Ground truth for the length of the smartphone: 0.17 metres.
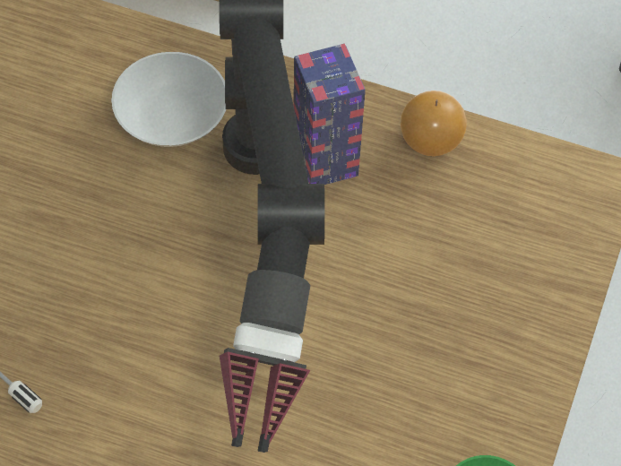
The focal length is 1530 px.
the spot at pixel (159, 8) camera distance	2.9 metres
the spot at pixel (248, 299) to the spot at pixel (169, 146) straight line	0.43 metres
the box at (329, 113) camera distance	1.82 metres
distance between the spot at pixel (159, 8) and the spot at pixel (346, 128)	1.13 metres
